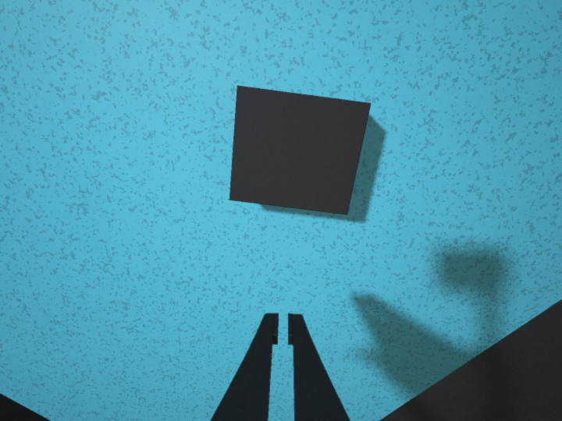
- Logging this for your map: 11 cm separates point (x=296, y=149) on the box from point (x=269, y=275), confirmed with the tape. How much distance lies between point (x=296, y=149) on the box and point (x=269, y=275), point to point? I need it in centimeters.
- It comes to 11 cm.
